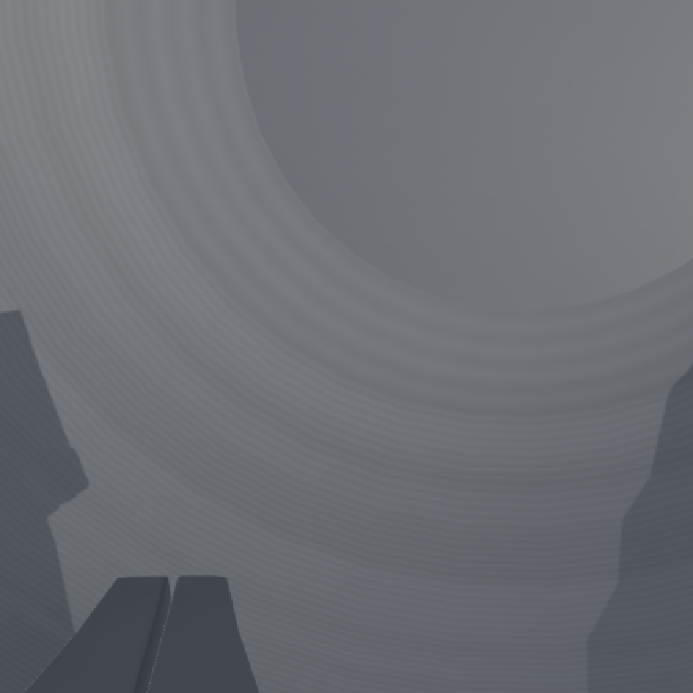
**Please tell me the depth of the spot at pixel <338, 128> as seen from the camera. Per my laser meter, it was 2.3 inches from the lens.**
2.3 inches.

